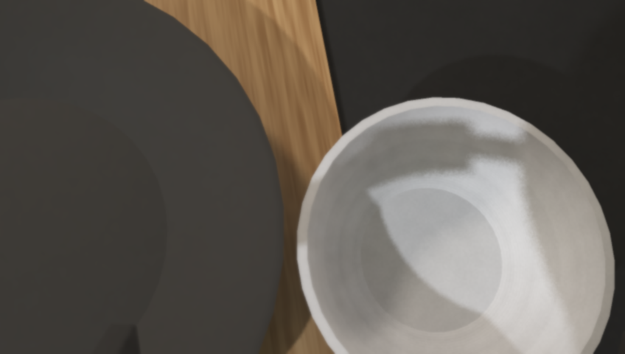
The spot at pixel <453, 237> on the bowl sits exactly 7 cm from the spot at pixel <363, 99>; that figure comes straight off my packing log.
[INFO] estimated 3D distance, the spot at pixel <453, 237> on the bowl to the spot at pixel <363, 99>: 7 cm
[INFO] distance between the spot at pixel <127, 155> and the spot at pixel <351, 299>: 10 cm
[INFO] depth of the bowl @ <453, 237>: 20 cm
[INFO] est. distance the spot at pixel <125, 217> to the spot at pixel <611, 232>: 20 cm
